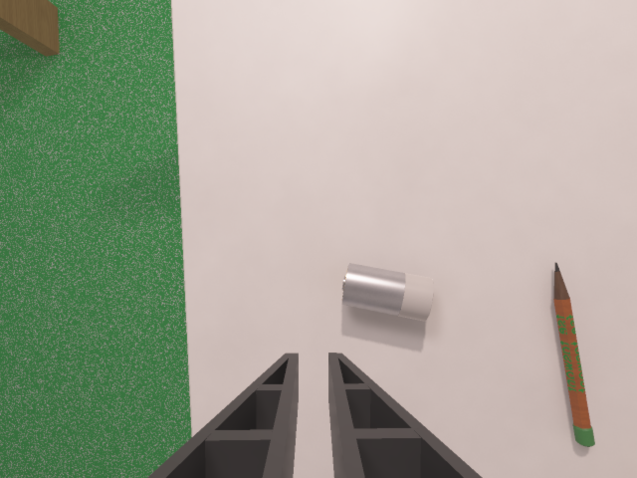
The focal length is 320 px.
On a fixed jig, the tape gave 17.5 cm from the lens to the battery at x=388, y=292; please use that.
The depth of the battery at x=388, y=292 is 17.5 cm.
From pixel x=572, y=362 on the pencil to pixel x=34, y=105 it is 166.9 cm.
